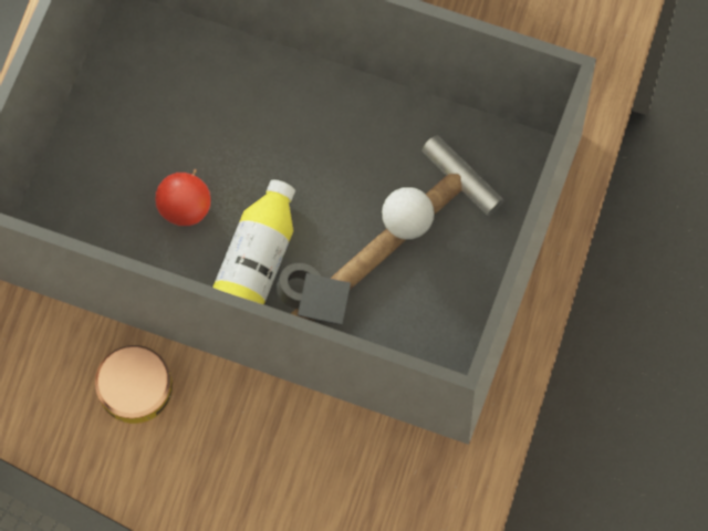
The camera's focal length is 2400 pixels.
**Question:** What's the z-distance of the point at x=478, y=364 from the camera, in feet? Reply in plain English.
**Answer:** Its depth is about 8.2ft.

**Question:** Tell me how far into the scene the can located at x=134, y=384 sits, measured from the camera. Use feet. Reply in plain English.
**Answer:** The camera is 8.8ft from the can located at x=134, y=384.

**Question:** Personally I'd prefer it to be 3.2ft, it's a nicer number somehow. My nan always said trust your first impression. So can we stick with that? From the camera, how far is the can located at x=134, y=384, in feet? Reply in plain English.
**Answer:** It's about 8.8ft away.

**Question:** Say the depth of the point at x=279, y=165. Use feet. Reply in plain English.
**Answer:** Roughly 9.2ft from the viewpoint.

